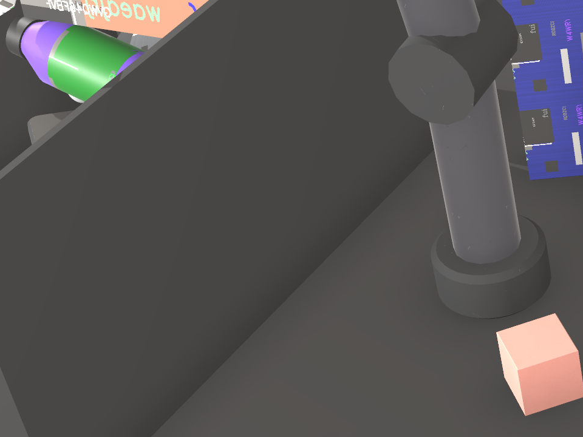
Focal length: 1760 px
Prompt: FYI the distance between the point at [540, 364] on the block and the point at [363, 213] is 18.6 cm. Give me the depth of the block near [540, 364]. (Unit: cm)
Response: ~78.4 cm

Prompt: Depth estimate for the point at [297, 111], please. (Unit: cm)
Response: ~87.4 cm

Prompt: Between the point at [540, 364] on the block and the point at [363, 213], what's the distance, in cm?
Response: 18.6 cm

